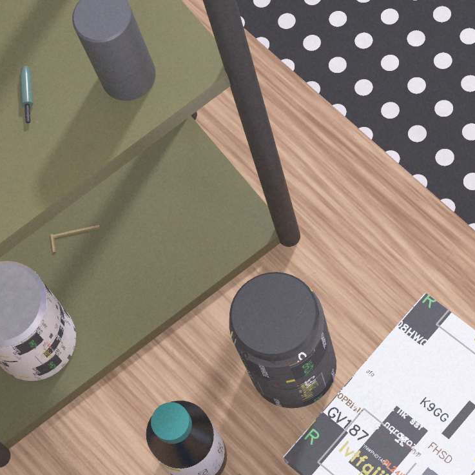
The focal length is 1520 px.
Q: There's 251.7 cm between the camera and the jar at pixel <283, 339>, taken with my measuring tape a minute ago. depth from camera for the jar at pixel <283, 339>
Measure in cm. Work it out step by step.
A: Distance = 251.7 cm (your figure)
Answer: 251.7 cm
